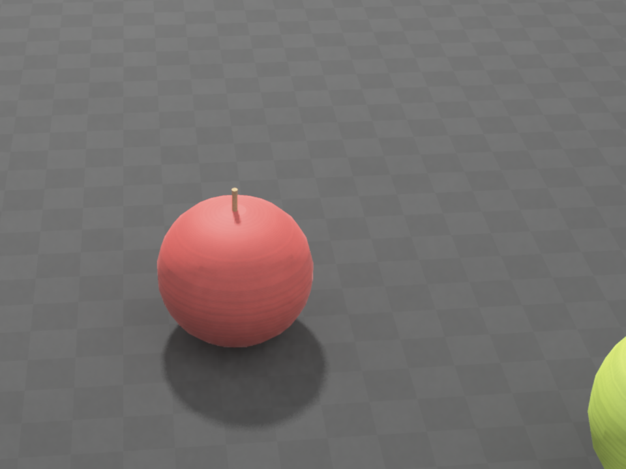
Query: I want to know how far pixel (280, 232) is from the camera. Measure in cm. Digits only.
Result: 54.1
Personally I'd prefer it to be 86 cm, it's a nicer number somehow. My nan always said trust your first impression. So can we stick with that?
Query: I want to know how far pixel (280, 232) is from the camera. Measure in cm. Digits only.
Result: 54.1
